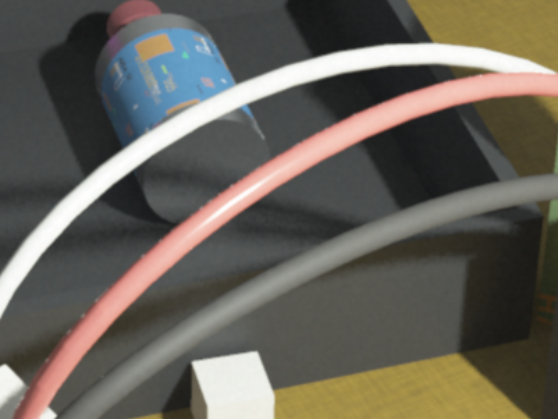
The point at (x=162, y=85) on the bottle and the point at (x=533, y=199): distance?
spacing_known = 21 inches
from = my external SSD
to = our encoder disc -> 12 inches.
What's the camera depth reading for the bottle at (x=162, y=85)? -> 50.1 inches.
